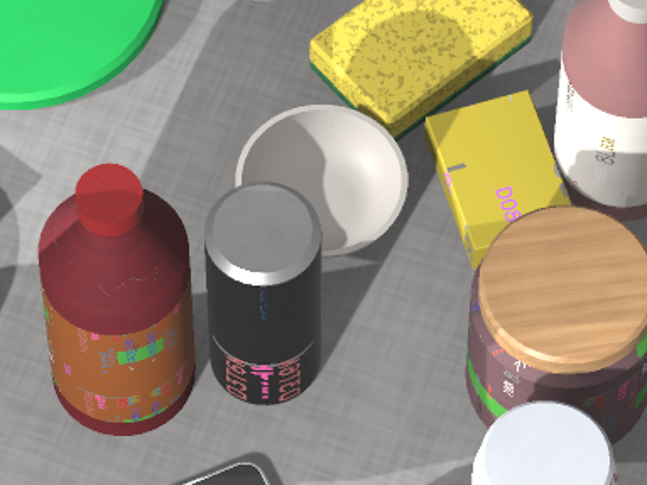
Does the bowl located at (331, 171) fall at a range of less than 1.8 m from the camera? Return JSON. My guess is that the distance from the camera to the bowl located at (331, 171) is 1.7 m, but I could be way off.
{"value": false}
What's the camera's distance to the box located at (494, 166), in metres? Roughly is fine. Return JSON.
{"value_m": 2.2}
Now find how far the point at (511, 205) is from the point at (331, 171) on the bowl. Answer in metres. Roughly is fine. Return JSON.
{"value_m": 0.1}
